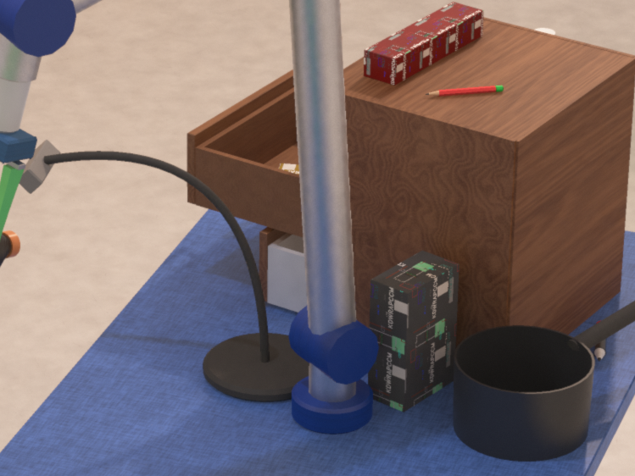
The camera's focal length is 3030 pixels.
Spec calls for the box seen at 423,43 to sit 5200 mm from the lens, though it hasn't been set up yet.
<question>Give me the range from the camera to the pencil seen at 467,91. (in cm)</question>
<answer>Its depth is about 374cm.</answer>
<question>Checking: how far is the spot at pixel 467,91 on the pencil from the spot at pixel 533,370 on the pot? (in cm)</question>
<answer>Roughly 36cm in a straight line.</answer>
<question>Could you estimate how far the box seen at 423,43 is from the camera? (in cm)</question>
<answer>I'd estimate 380cm.</answer>
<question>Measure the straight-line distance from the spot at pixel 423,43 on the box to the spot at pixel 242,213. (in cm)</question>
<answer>That's roughly 34cm.</answer>
